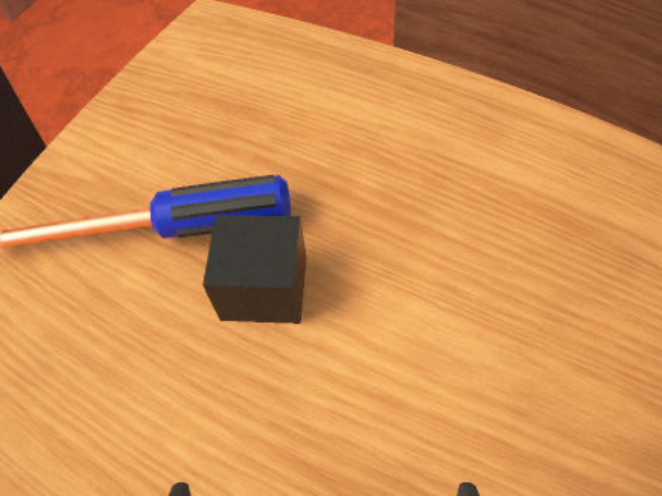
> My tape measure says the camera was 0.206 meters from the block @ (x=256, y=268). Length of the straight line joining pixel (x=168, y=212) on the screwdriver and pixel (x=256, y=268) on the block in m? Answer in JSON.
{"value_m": 0.054}
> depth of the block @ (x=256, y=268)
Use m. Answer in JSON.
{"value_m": 0.206}
